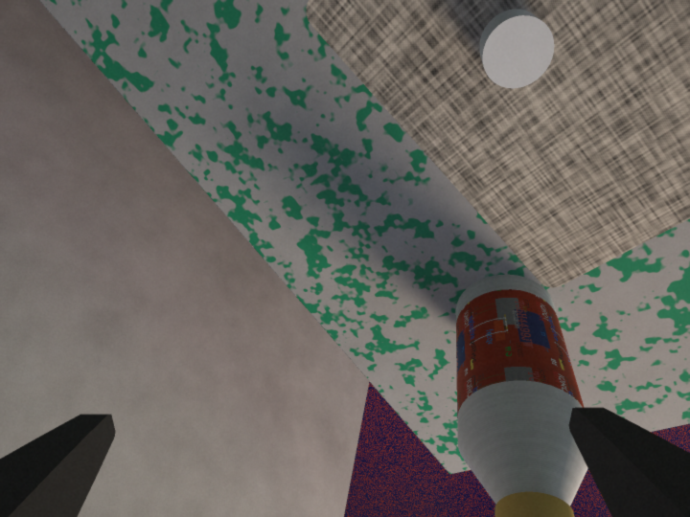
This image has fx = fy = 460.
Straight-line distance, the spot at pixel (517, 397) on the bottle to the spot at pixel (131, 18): 0.261 m.
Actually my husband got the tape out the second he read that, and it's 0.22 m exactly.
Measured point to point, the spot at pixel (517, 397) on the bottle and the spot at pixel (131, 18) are 0.22 m apart.
